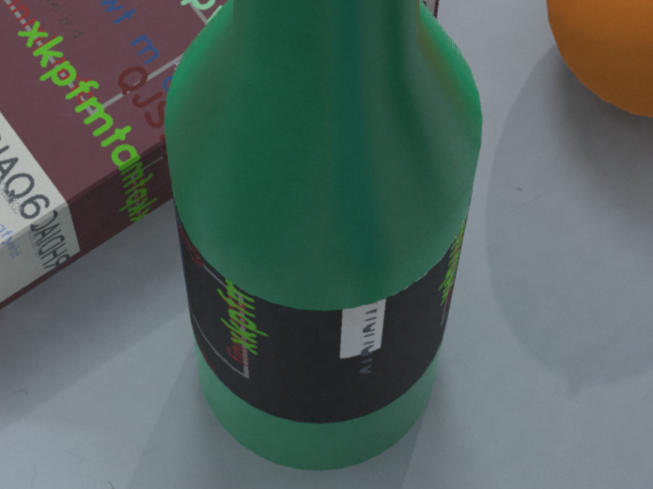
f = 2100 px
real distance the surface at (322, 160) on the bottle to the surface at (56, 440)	0.177 metres
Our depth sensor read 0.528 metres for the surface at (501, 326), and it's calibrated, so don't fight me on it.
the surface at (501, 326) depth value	0.528 metres
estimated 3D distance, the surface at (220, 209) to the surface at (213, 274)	0.032 metres
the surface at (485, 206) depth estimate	0.54 metres
